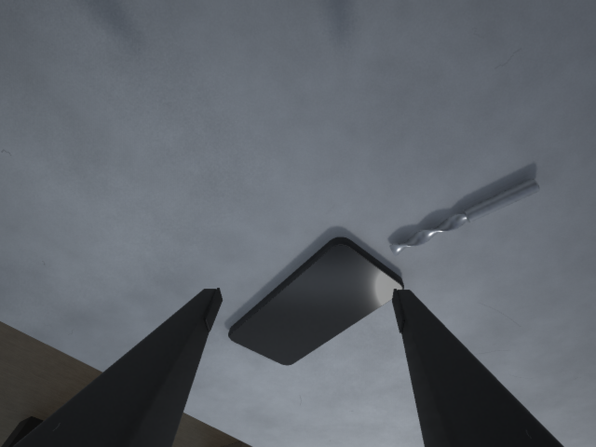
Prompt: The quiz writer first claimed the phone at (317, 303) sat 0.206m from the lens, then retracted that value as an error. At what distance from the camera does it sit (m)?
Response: 0.233

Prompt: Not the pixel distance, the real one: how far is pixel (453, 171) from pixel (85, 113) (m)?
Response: 0.21

